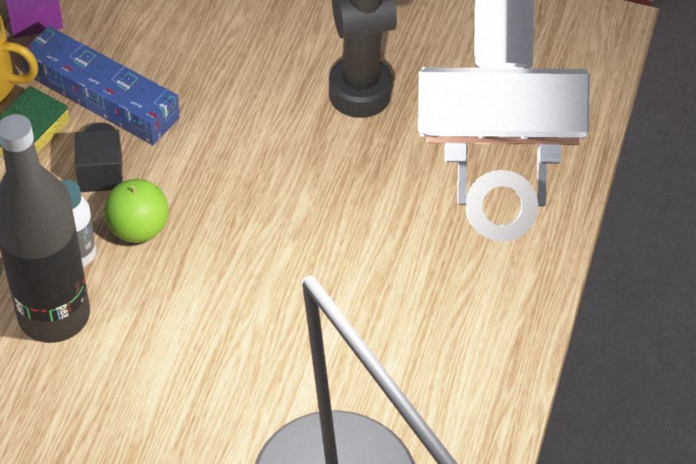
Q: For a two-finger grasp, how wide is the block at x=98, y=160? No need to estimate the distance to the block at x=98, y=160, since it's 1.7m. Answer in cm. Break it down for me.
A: Distance from the camera = 170.0 cm (your figure)
Endpoints: (74, 162), (121, 159)
Size in the image = √((121 - 74)² + (162 - 159)²) = 47 px
Focal length ≈ 1610 px
Physical size = distance from the camera · size in the image / focal length = 170.0 · 47 / 1610 = 5.0 cm
